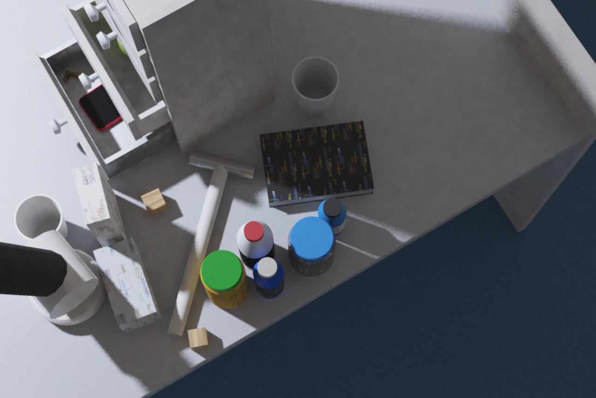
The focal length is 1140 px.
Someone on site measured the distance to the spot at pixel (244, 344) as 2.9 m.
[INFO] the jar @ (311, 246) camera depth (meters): 2
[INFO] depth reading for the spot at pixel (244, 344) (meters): 2.9
